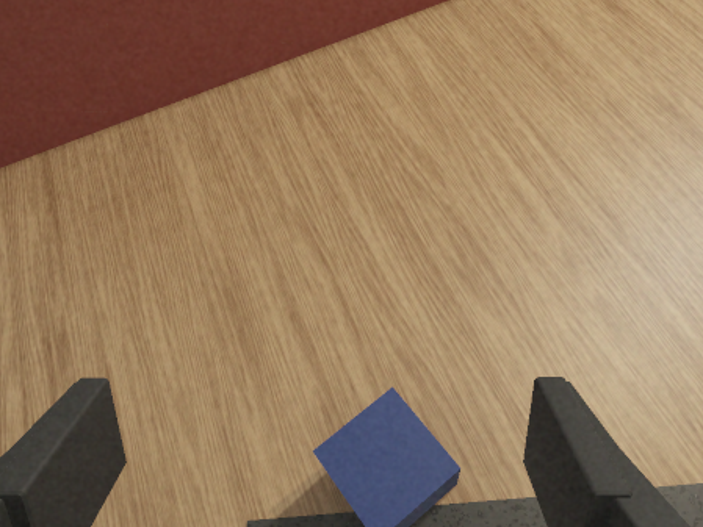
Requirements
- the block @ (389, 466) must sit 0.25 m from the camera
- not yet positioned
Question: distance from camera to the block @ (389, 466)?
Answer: 0.238 m from the camera.

